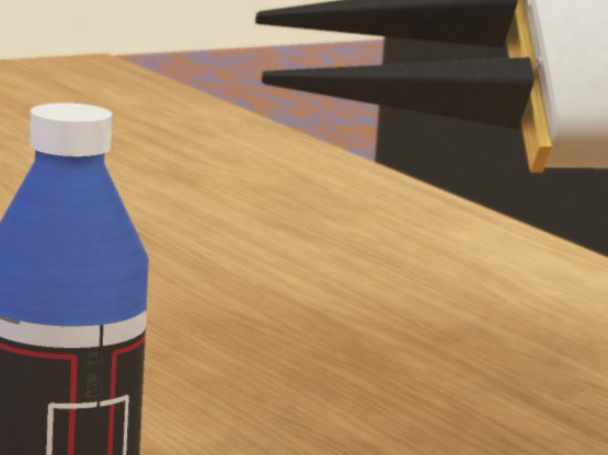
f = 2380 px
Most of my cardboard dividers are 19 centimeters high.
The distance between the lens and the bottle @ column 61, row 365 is 88 centimeters.
